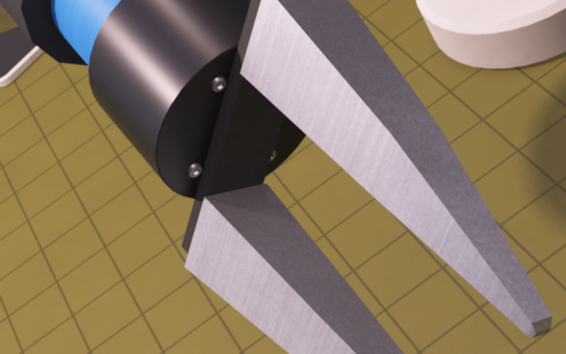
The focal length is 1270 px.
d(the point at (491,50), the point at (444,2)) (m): 0.042
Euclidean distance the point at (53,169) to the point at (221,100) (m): 0.475
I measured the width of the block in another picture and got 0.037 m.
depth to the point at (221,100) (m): 0.4
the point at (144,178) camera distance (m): 0.803
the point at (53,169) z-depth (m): 0.855
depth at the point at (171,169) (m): 0.407
